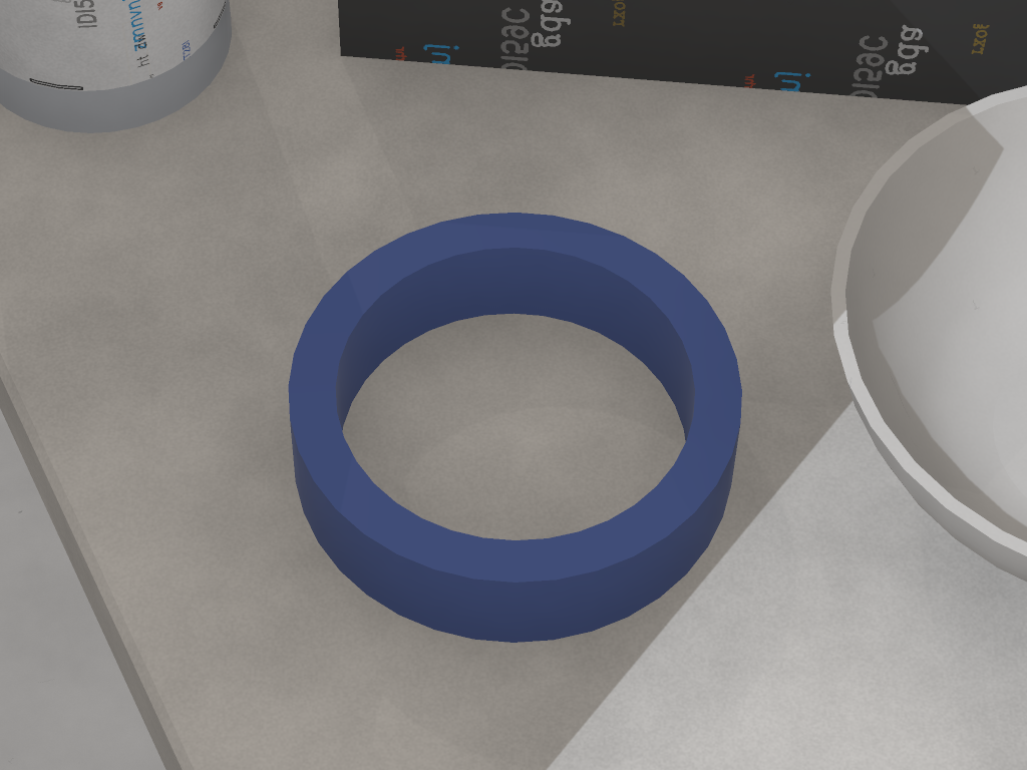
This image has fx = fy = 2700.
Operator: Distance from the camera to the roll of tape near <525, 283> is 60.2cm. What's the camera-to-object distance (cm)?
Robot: 60.2cm.
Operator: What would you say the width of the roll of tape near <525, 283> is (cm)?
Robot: 9.4cm.
